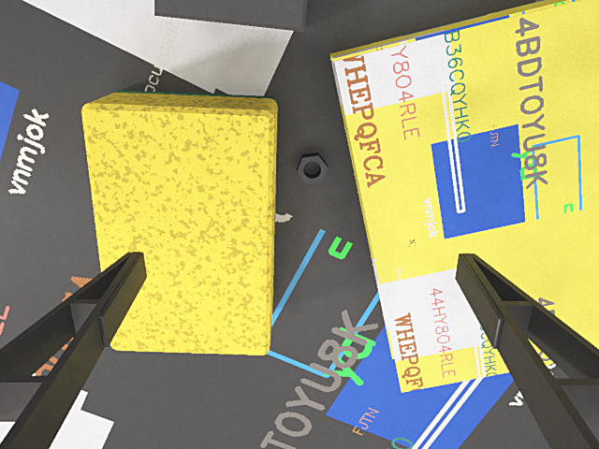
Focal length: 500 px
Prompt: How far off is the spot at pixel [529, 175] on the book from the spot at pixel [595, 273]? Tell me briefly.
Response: Somewhere around 6.1 cm.

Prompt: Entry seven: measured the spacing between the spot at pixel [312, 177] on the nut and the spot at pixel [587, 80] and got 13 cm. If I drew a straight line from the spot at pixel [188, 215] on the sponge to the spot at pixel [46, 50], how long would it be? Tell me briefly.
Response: 10.8 cm

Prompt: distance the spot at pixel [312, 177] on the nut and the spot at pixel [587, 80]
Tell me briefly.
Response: 13 cm

